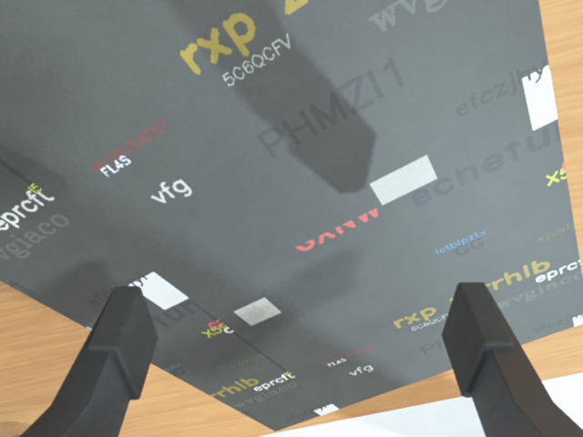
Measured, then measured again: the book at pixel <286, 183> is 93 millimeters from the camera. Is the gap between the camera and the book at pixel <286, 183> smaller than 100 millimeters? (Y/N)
Y
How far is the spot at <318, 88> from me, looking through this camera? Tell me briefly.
Depth: 79 millimeters.
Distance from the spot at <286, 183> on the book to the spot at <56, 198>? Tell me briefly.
It comes to 49 millimeters.
